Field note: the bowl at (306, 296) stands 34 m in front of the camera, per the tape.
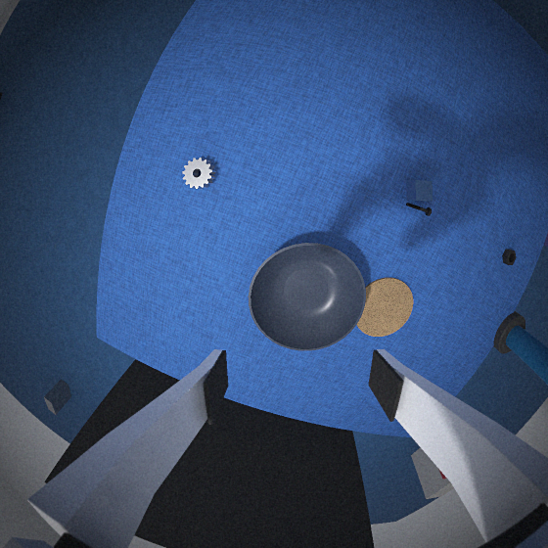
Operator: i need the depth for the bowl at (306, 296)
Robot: That 34 m doesn't fit this picture. I'd estimate 33.9 centimetres.
